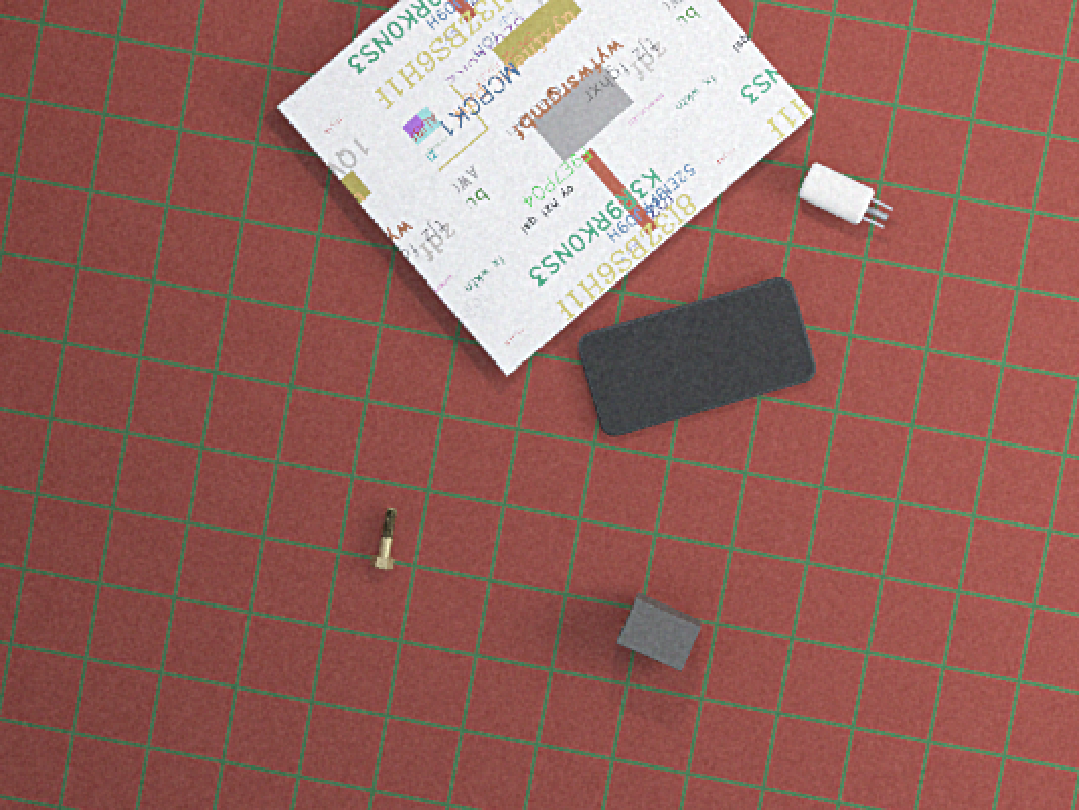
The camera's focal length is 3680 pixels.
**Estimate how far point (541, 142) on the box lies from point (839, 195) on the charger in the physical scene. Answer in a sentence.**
A straight line from point (839, 195) on the charger to point (541, 142) on the box would be 19 cm long.

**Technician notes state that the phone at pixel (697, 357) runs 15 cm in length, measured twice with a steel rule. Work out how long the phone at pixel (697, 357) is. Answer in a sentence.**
The true length of the phone at pixel (697, 357), not its pixel size, is 15 cm.

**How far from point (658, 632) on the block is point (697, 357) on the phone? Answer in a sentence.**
Measured point to point, point (697, 357) on the phone and point (658, 632) on the block are 19 cm apart.

